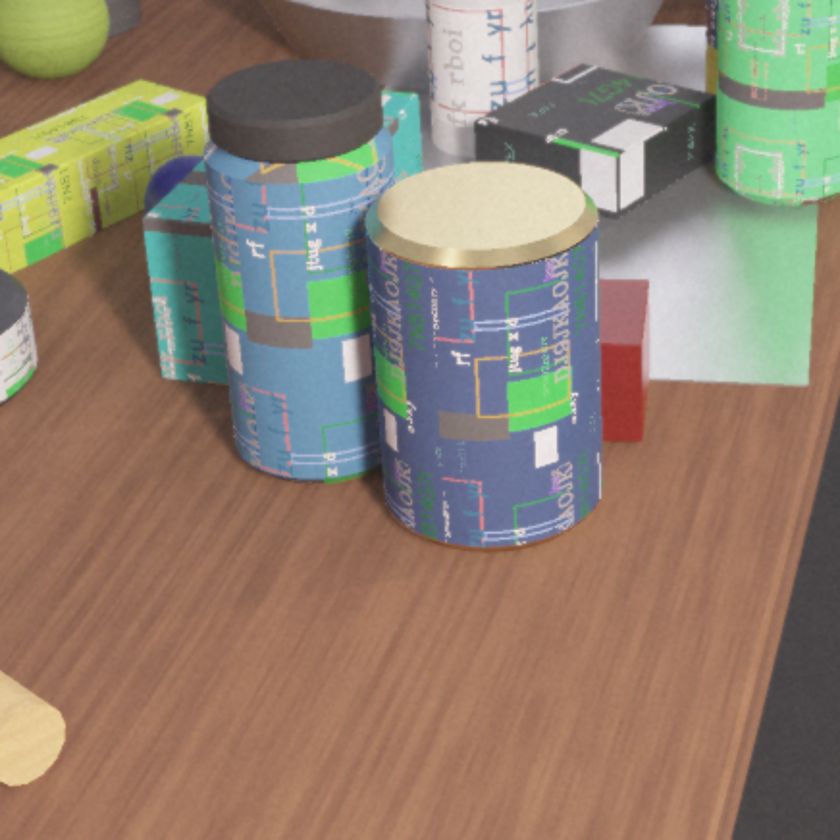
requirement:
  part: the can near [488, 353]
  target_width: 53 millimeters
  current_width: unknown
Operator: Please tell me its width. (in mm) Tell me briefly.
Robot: Approximately 72 millimeters.
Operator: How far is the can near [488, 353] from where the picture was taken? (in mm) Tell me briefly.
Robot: Roughly 671 millimeters.
